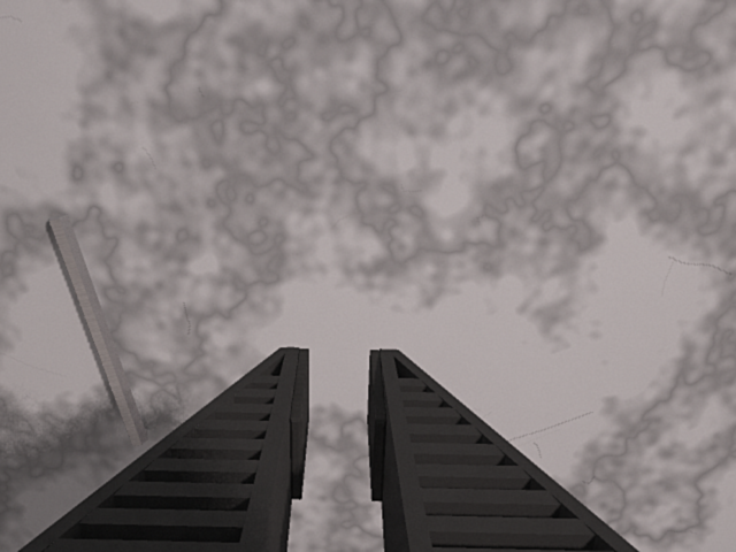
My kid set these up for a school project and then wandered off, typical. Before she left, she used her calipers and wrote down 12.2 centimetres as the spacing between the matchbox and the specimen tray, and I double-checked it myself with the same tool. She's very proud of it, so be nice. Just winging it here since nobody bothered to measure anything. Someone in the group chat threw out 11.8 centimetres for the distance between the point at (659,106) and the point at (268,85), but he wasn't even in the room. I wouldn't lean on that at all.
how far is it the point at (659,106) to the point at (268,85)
10.6 centimetres.
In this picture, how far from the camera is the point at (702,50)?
17 centimetres.
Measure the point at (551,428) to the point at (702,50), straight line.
12 centimetres.
